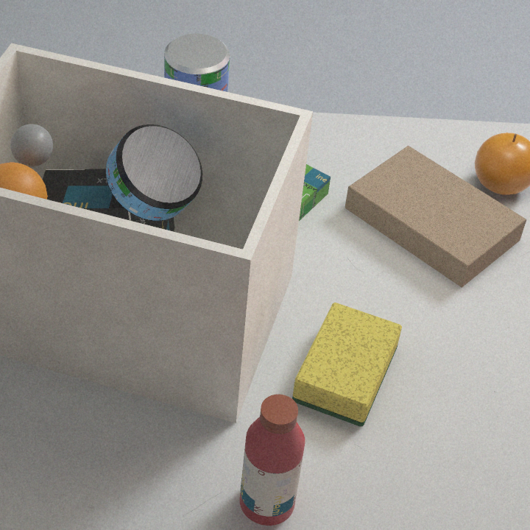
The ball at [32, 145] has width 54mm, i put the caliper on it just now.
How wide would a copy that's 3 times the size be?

That comes to 162mm.

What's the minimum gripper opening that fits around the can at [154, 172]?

116mm

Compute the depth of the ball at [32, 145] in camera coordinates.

The depth is 1496mm.

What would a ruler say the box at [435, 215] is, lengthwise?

234mm.

